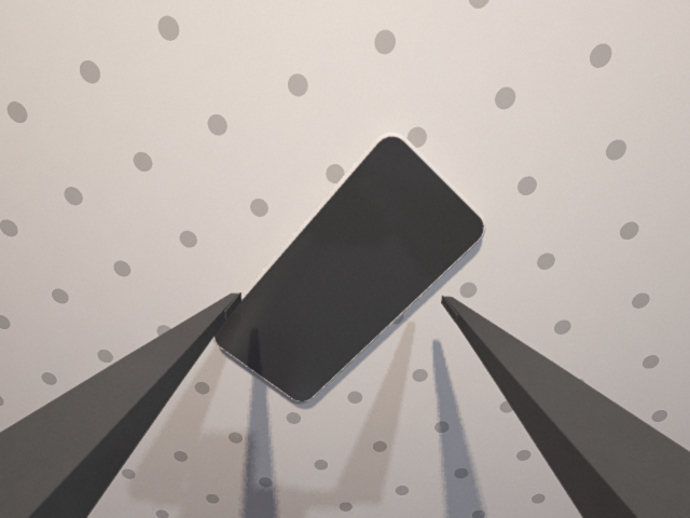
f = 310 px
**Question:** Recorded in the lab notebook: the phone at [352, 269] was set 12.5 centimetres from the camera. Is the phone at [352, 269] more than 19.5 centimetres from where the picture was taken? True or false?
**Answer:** False.

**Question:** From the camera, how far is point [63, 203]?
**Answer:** About 12.5 centimetres.

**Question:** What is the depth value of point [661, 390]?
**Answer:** About 14.7 centimetres.

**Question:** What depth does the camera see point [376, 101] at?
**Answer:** About 11.2 centimetres.

